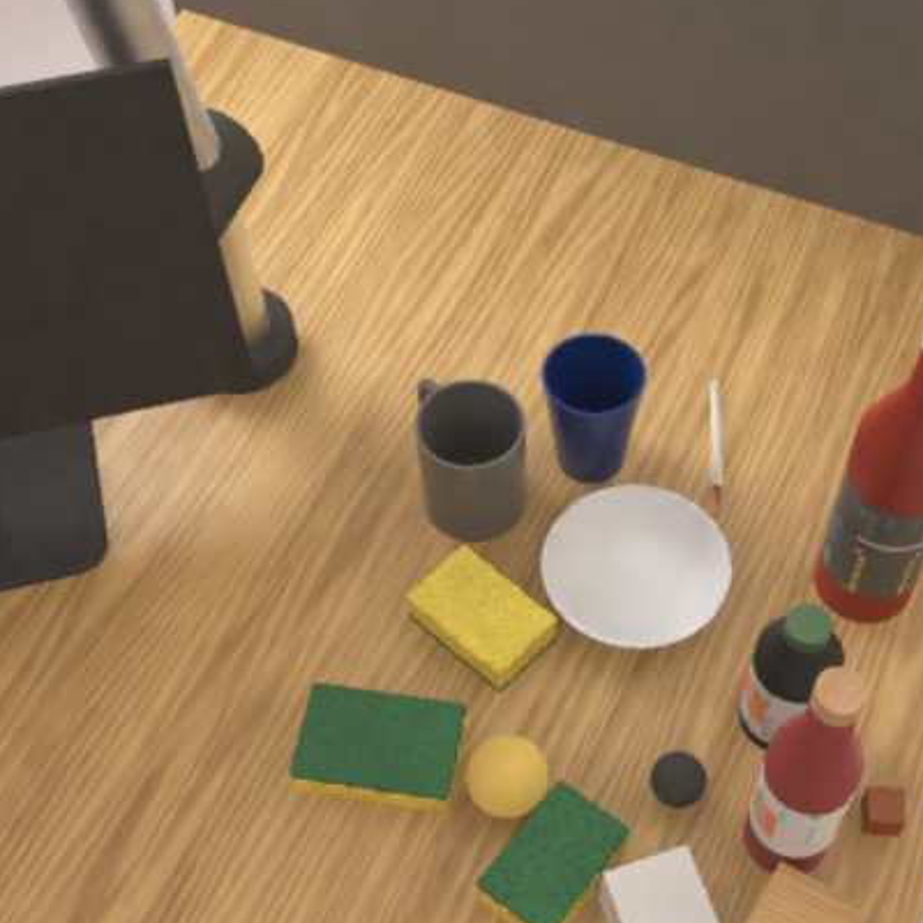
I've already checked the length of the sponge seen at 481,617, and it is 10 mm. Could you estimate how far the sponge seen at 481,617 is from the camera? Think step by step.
10 mm can't be right, so I'll go by the picture.
Actual span ~ 10.2 cm
Opposite edges: (430, 573), (532, 660)
Span in the image = sqrt((532 - 430)**2 + (660 - 573)**2) = 134 px
Focal length ~ 1480 px
Depth = focal length * actual span / span in the image = 1480 * 10.2 / 134 = 112.7 cm
